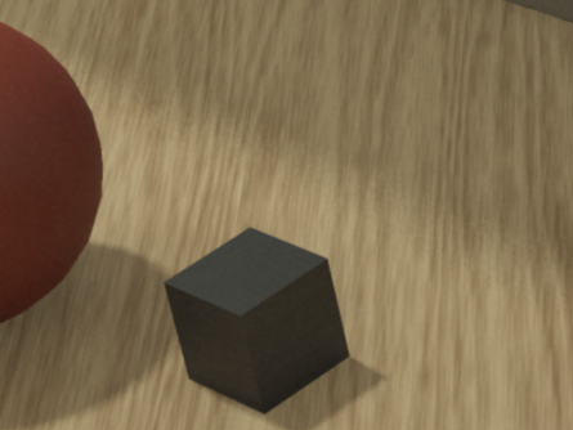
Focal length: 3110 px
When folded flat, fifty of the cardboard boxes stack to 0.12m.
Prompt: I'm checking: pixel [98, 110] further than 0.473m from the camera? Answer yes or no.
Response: Yes

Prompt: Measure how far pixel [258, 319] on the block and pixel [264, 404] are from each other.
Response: 0.018m

